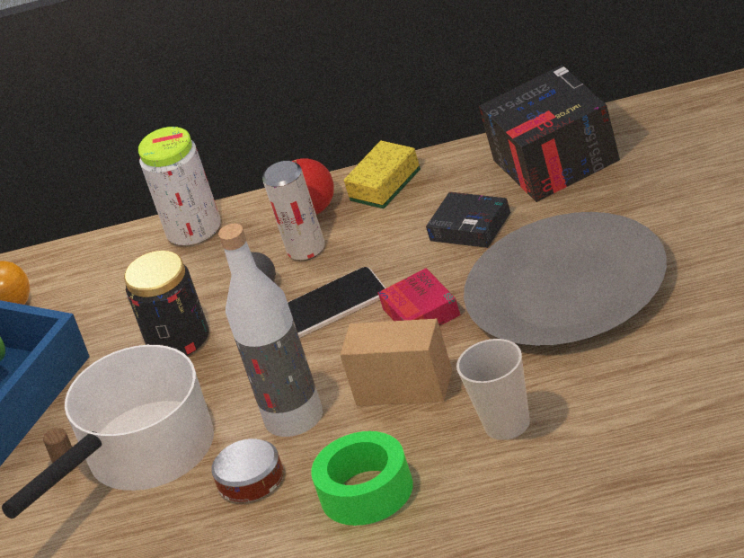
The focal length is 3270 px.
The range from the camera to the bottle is 4 metres.
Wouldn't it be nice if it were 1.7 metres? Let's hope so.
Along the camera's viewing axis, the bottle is 4 metres out.
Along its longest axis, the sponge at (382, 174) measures 0.1 metres.
